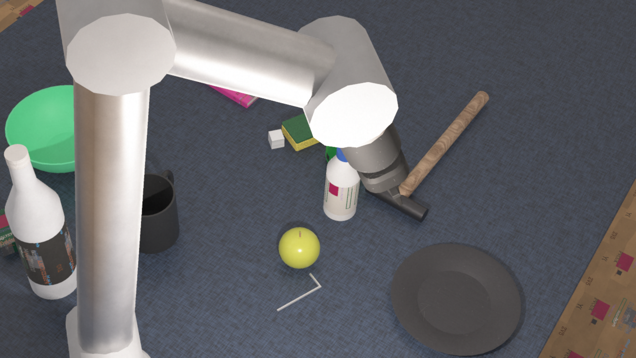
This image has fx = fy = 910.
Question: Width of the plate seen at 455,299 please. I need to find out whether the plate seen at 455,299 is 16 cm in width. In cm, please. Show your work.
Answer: Depth ≈ 141.3 cm
Opposite edges: (392, 281), (519, 317)
Span in the image = √((519 − 392)² + (317 − 281)²) = 132 px
Real span = depth × span in the image / focal length = 141.3 × 132 / 910 = 20.5 cm
